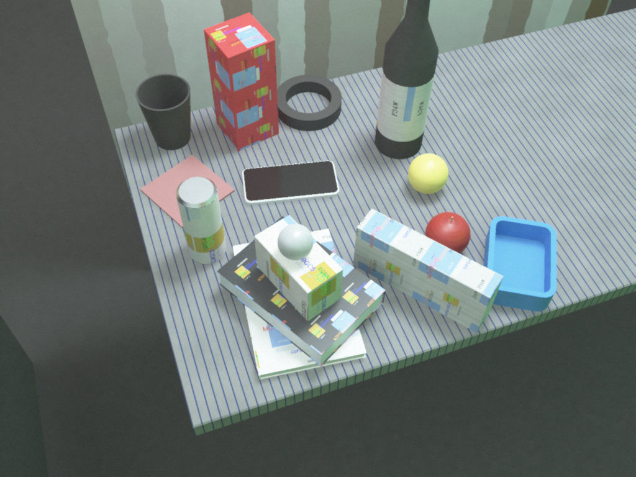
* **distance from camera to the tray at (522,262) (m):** 1.022
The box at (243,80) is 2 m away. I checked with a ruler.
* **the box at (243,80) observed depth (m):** 2
